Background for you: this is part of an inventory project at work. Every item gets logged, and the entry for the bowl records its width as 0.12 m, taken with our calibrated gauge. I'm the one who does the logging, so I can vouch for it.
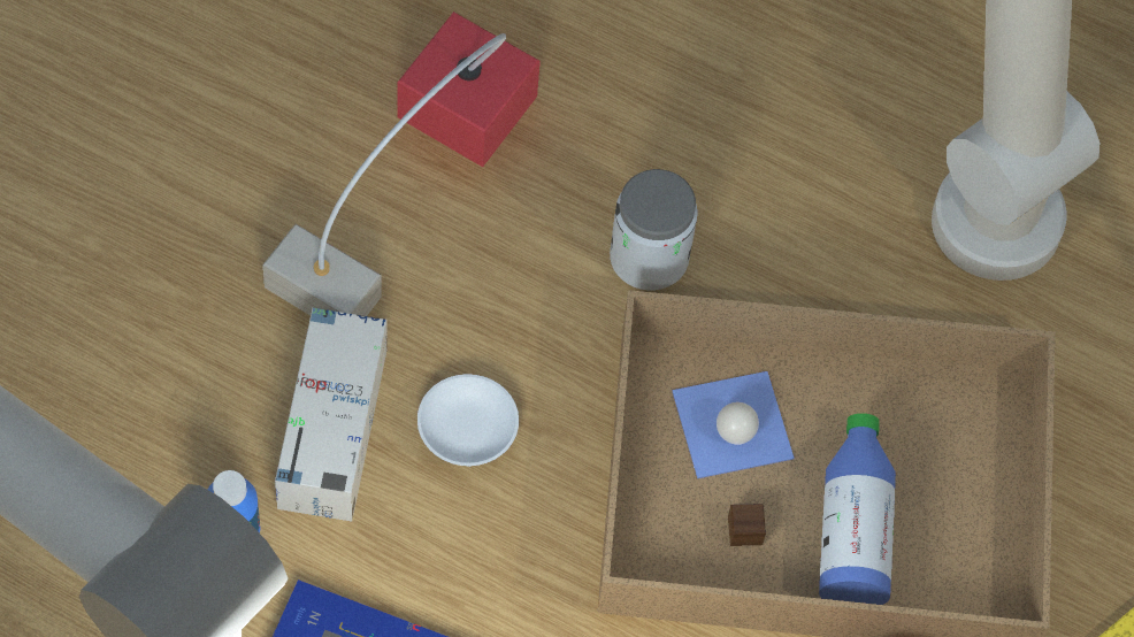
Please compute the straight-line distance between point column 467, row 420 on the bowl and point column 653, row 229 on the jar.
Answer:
approximately 0.32 m
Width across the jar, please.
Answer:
approximately 0.1 m
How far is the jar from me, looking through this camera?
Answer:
approximately 3.59 m
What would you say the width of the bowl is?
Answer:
0.12 m
